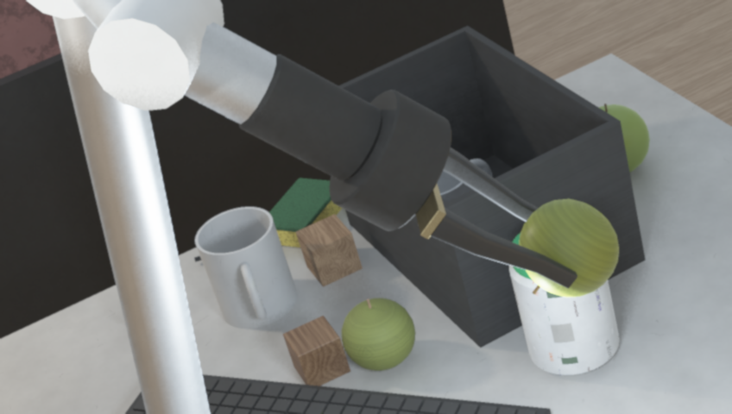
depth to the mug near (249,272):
160.9 cm
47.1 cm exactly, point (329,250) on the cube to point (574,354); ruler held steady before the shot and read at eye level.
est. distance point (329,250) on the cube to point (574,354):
47.1 cm
